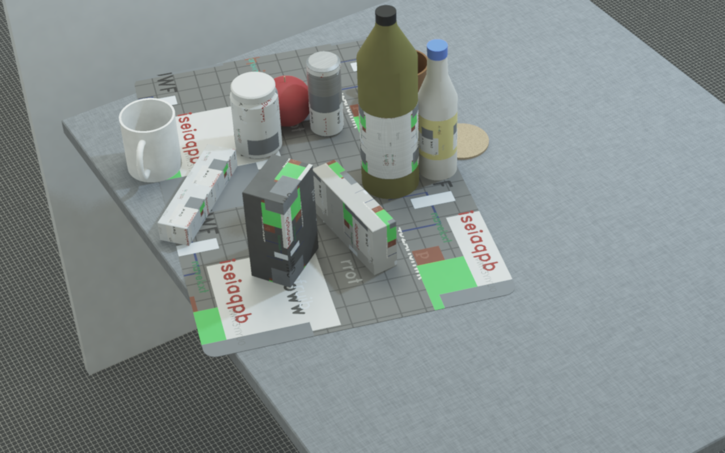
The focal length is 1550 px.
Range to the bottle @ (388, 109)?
2.22 meters
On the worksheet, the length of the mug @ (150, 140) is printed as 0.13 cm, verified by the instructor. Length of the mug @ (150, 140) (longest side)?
I think there's been a mix-up: it looks like 0.13 meters, not 0.13 cm.
